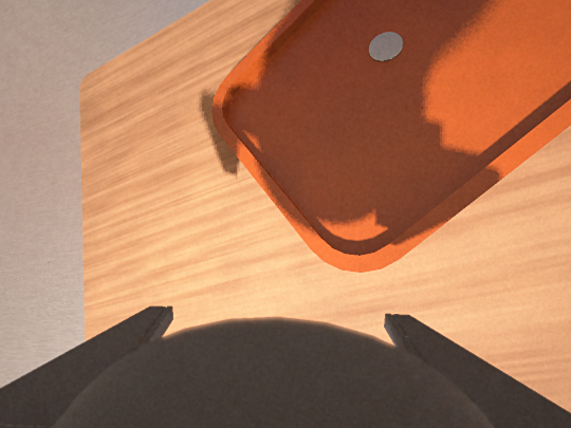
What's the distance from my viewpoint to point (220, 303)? around 0.174 meters
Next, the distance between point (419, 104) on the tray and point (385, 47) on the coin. around 0.04 meters
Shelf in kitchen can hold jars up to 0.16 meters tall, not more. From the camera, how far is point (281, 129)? around 0.176 meters
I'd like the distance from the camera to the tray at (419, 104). around 0.153 meters
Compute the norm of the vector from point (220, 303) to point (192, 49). around 0.191 meters
